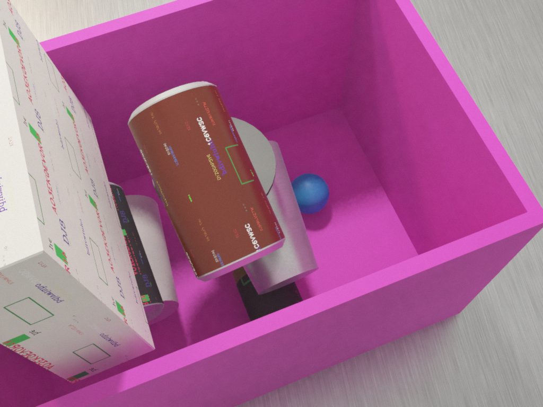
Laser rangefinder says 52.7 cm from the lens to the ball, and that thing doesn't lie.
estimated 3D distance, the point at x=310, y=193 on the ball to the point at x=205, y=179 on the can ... 19 cm
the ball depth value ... 52.7 cm
